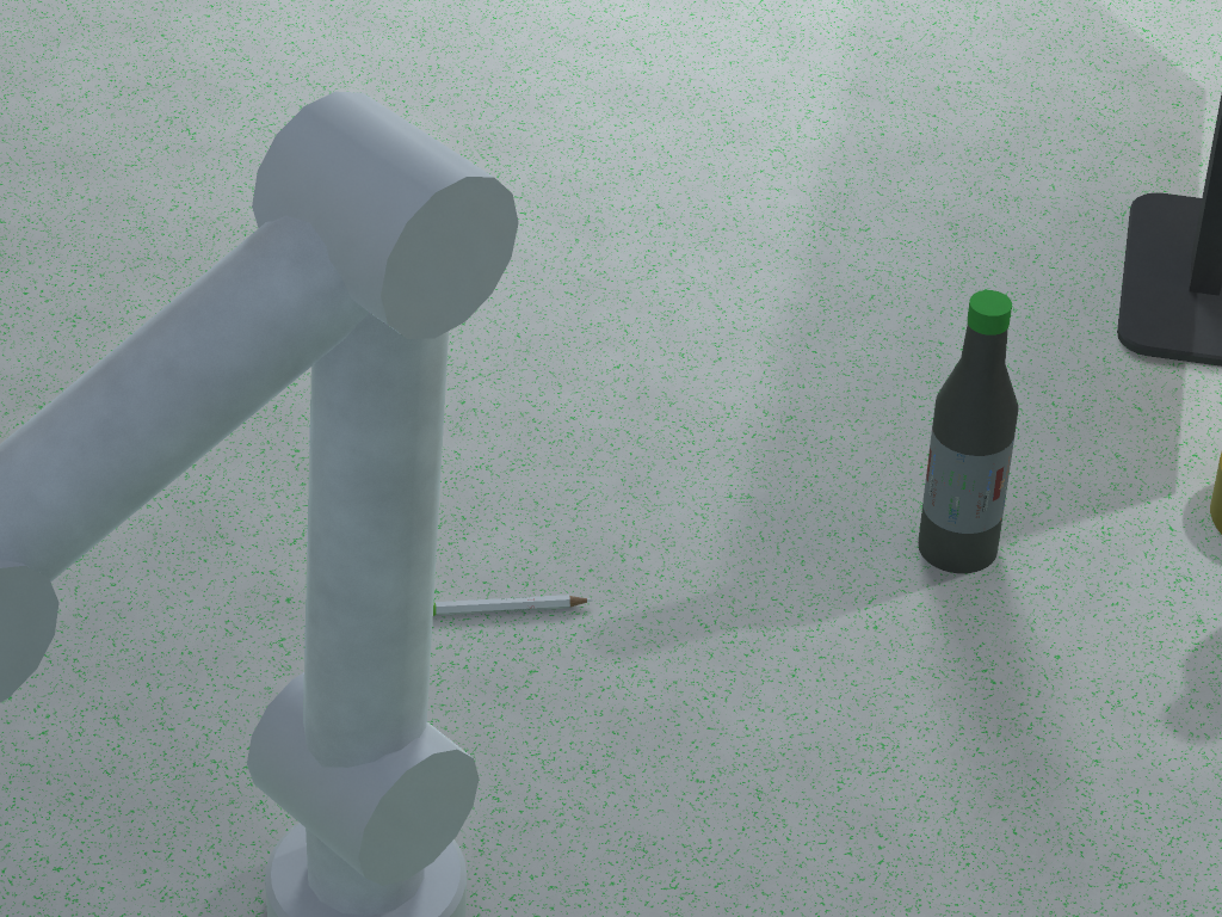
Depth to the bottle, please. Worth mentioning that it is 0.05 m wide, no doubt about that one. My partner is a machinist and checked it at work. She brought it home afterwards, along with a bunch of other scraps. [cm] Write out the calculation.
Real size = 5.0 cm (your figure)
Opposite edges: (932, 426), (1013, 437)
Size in pixels = sqrt((1013 - 932)^2 + (437 - 426)^2) = 82 px
Focal length: about 3190 px
Depth = focal length * real size / size in pixels = 3190 * 5.0 / 82 = 194.5 cm
